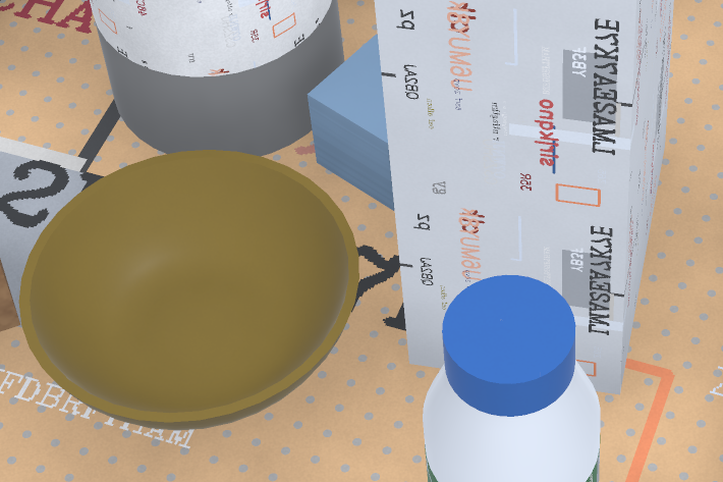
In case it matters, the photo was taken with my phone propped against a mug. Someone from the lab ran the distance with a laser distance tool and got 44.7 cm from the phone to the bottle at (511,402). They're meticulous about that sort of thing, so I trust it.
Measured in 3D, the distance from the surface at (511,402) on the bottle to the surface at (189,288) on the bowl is 17.8 cm.
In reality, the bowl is 9.5 cm wide.
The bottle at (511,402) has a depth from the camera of 44.7 cm.
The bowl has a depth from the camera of 59.8 cm.
